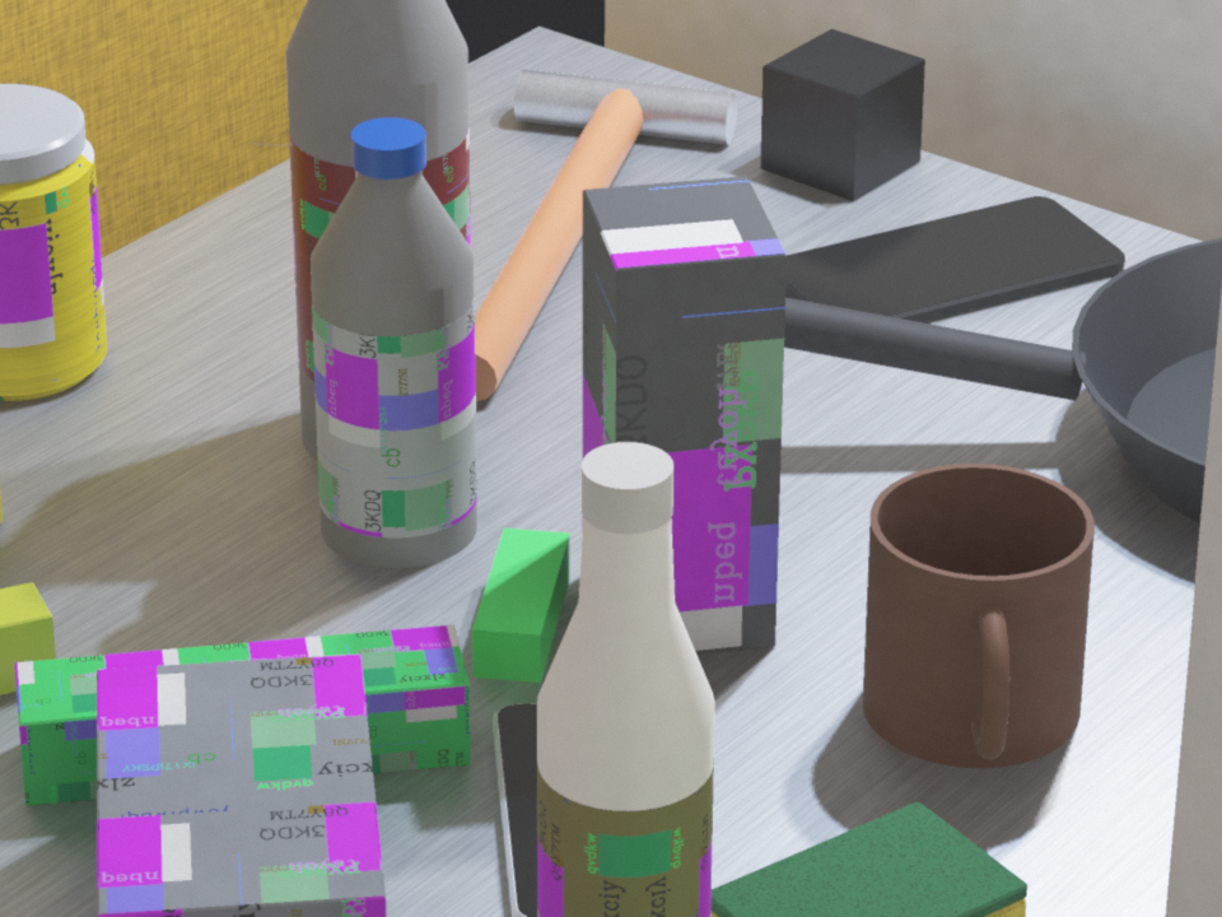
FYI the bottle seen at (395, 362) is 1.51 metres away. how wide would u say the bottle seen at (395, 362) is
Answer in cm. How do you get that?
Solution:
Distance from the camera = 151.0 cm, as given
Endpoints: (313, 345), (474, 340)
Apparent span = √((474 - 313)² + (345 - 340)²) = 161 px
Focal length ≈ 4050 px
Actual span = distance from the camera × apparent span / focal length = 151.0 × 161 / 4050 = 6.0 cm
